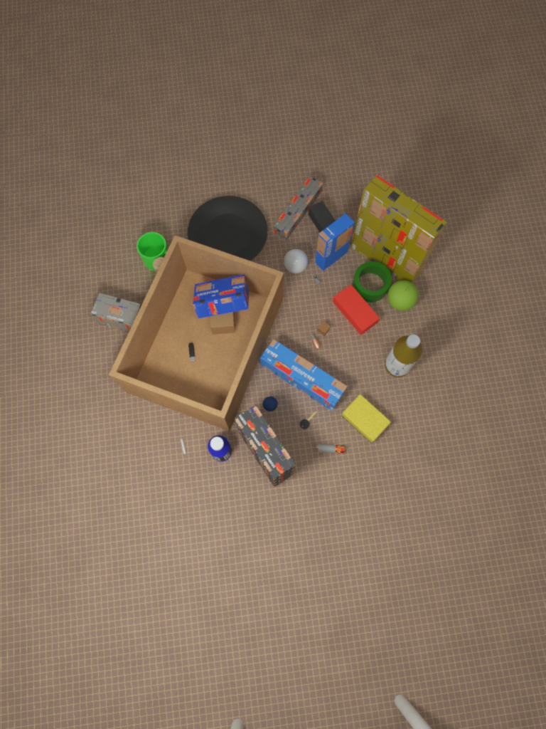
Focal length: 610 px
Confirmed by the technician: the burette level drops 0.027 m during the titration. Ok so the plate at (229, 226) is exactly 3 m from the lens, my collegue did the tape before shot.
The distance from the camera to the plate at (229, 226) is 3 m.
